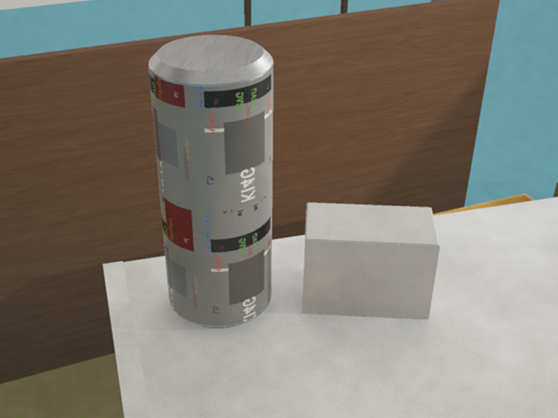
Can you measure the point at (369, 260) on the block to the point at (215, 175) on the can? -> 9 centimeters
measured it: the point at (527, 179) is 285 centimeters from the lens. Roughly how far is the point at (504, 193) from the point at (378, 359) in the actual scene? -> 254.4 centimeters
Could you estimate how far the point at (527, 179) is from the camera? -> 285 centimeters
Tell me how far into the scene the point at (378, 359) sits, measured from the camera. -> 34.4 centimeters
